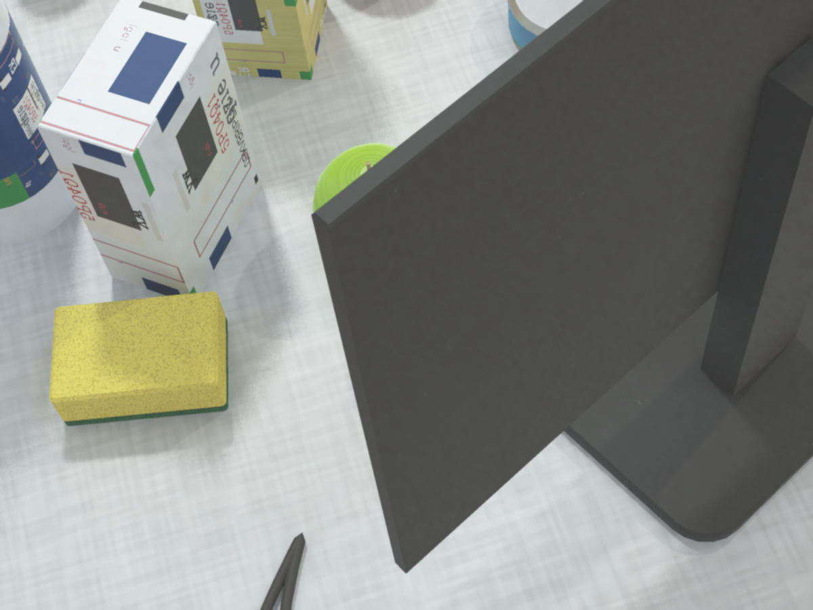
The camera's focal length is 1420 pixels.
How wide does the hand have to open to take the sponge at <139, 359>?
That'd be about 7.1 cm.
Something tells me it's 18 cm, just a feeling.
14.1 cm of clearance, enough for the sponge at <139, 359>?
Yes
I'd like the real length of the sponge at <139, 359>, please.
I'd put the sponge at <139, 359> at 10.4 cm.
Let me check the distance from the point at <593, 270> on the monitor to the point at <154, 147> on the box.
It comes to 28.2 cm.
